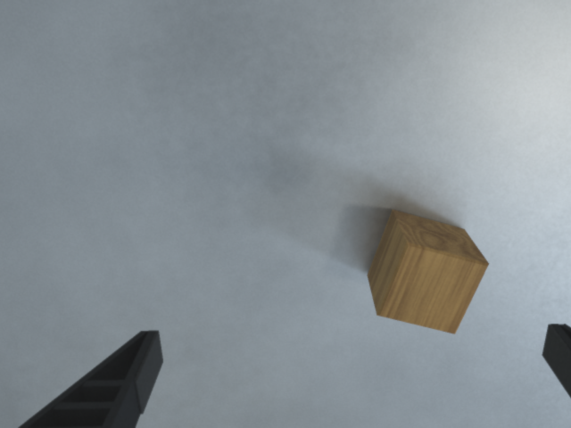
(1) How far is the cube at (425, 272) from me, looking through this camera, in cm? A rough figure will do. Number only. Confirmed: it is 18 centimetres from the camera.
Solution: 18
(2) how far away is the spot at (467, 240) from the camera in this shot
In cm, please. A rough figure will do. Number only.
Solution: 19
